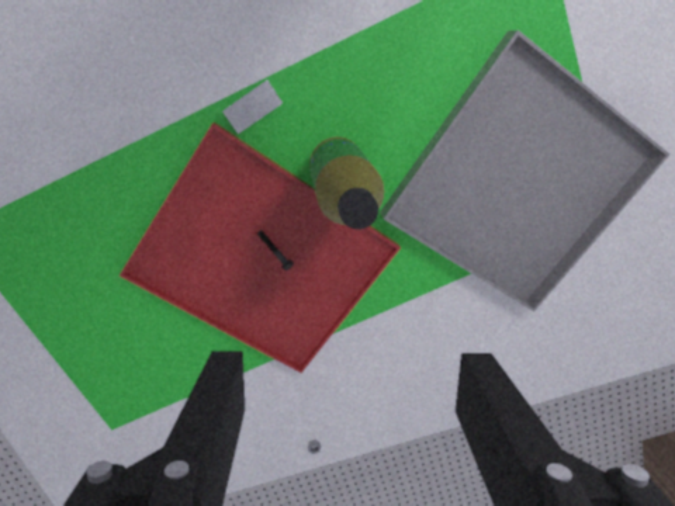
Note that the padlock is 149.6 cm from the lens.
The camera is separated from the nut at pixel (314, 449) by 67.8 cm.
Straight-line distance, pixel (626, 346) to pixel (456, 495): 138.4 cm.
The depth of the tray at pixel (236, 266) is 56.6 cm.
